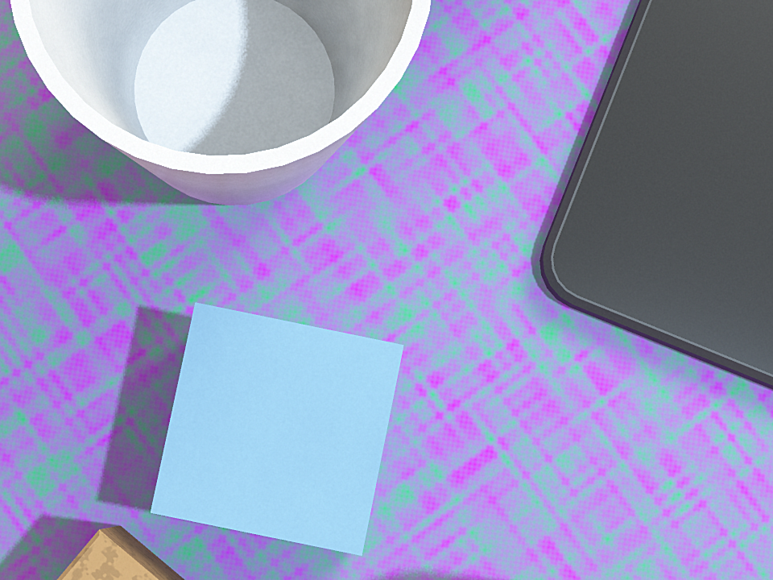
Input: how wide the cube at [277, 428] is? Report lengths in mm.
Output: I'd say 41 millimeters.
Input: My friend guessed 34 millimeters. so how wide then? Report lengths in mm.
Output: Around 41 millimeters across.
